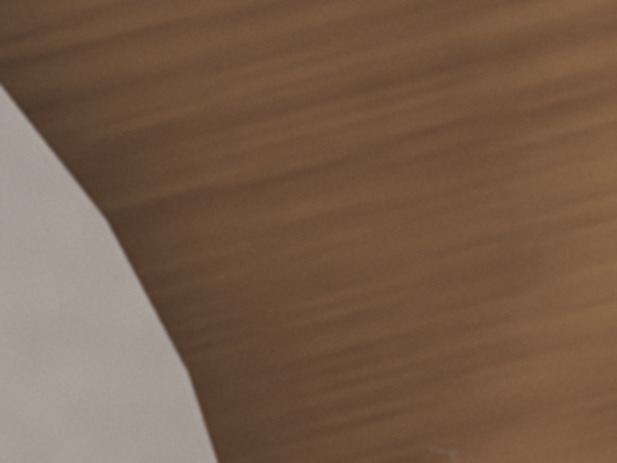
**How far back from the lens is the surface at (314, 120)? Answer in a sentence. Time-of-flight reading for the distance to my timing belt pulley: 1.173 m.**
The surface at (314, 120) sits about 0.141 m away.

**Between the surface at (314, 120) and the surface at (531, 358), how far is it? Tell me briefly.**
0.047 m

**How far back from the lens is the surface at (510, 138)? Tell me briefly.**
Roughly 0.142 m.

